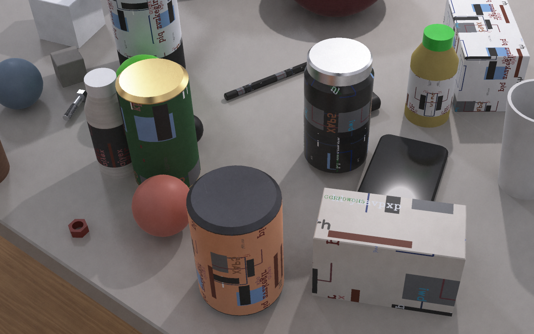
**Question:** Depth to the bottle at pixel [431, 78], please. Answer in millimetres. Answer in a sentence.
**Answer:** The bottle at pixel [431, 78] sits 731 millimeters from the camera.

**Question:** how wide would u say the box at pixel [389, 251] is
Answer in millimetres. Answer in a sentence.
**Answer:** The span of the box at pixel [389, 251] from edge to edge is 117 millimeters.

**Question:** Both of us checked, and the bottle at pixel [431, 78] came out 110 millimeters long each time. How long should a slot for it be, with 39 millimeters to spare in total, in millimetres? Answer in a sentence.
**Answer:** That would be 149 millimeters.

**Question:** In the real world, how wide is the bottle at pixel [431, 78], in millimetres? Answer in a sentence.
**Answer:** Measured across, the bottle at pixel [431, 78] comes to 46 millimeters.

